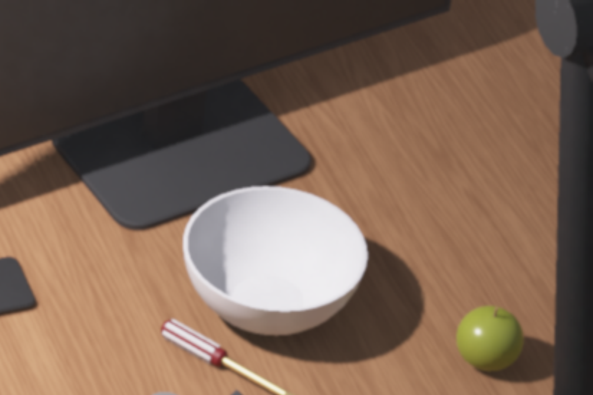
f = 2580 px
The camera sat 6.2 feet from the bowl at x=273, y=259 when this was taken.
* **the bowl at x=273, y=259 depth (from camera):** 6.2 feet
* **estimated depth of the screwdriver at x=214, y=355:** 5.9 feet
